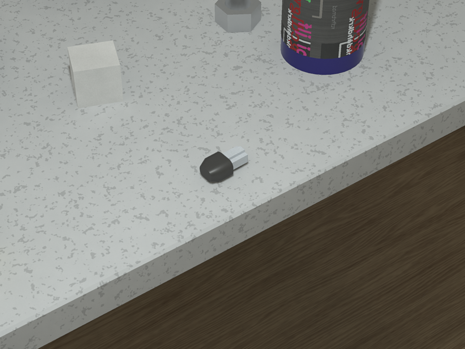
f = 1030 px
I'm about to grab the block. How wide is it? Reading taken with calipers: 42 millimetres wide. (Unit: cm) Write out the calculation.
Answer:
Actual size ≈ 4.2 cm (as stated)
So the width is 4.2 cm.
